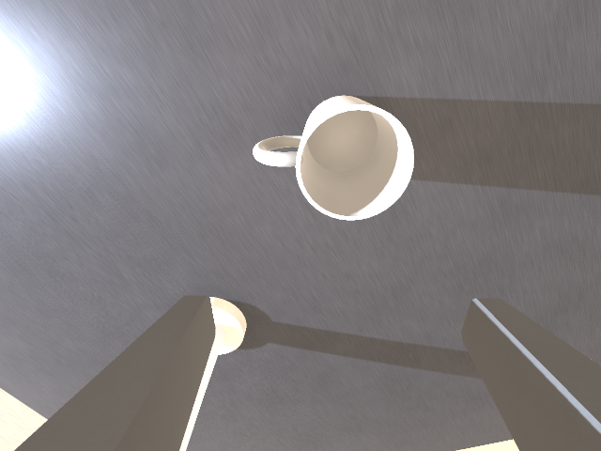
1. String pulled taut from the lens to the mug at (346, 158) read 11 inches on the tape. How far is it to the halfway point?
Going by the figure you gave, it's 5.5 inches.
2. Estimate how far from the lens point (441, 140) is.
The camera is 10.7 inches from point (441, 140).
